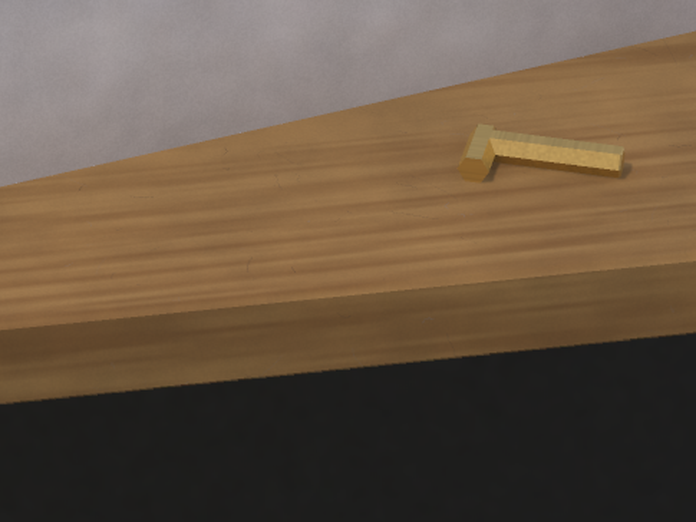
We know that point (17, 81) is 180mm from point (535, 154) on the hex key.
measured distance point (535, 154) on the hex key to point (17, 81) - 180mm
